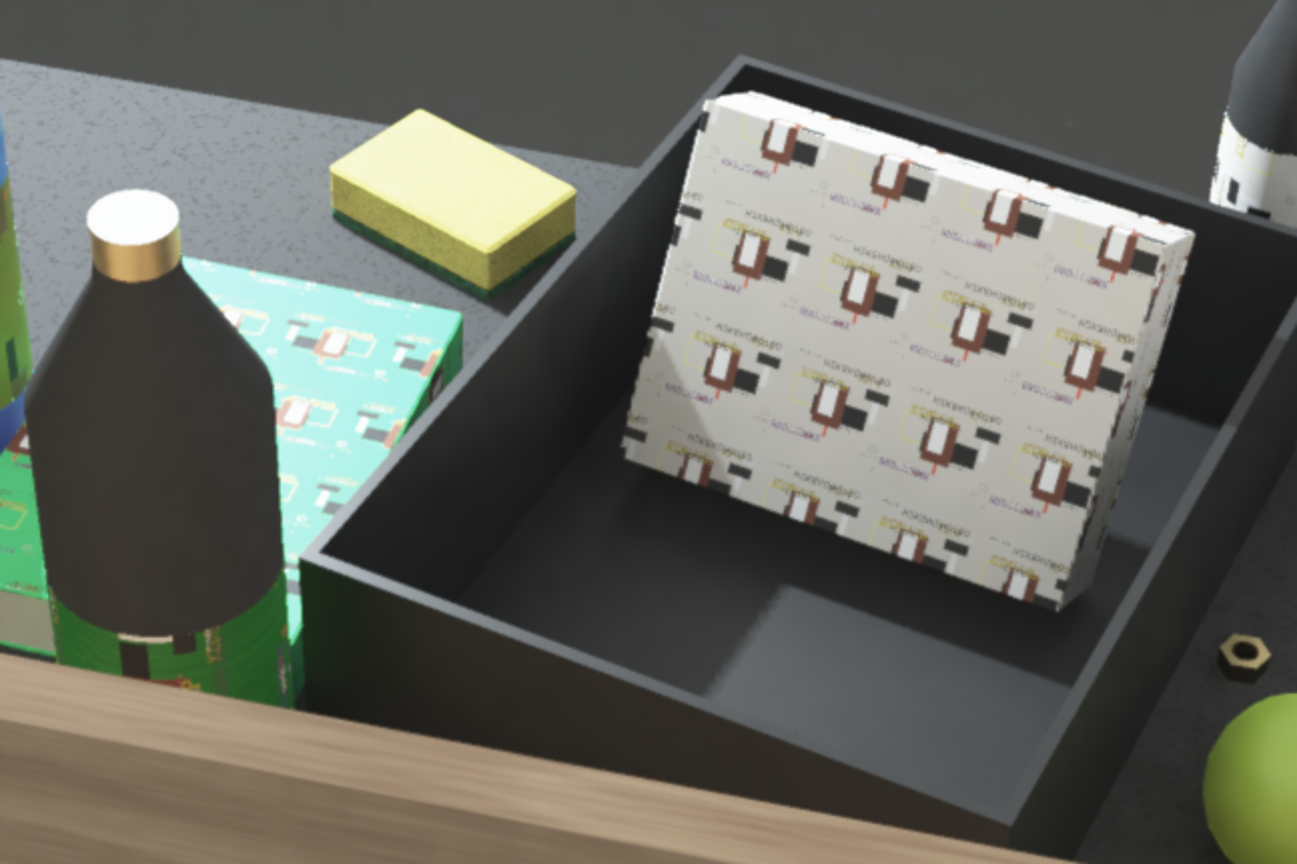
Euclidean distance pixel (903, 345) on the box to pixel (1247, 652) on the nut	0.2 meters
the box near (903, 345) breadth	0.22 meters
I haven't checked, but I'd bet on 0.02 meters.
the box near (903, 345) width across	0.22 meters
